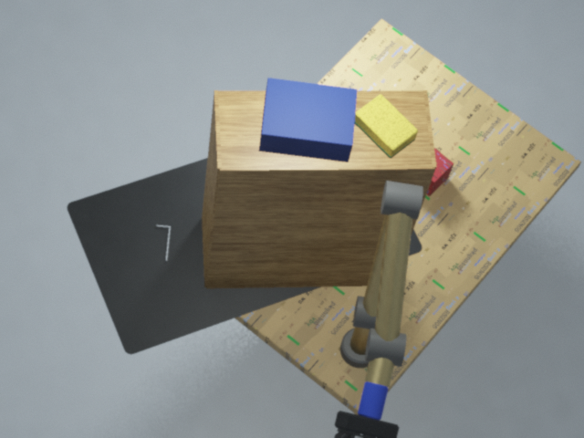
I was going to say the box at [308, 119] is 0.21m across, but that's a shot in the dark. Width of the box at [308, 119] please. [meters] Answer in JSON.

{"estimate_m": 0.17}

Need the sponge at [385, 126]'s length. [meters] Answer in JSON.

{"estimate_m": 0.11}

